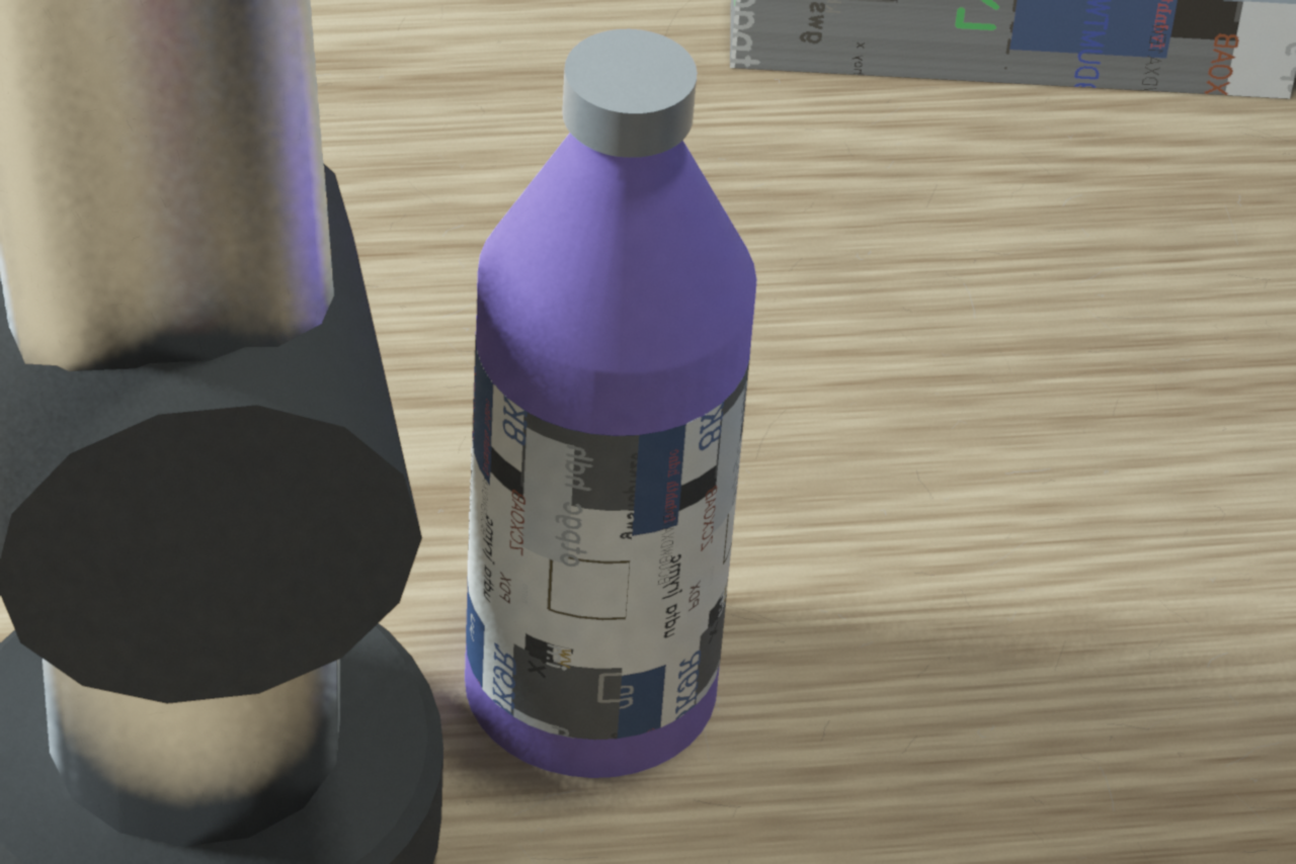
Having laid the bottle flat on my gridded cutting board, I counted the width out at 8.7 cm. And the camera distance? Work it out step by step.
Actual size = 8.7 cm (from the question)
Edges: (473, 390), (743, 415)
Size in pixels = sqrt((743 - 473)^2 + (415 - 390)^2) = 271 px
Focal length ≈ 3980 px
Depth = focal length * actual size / size in pixels = 3980 * 8.7 / 271 = 127.8 cm
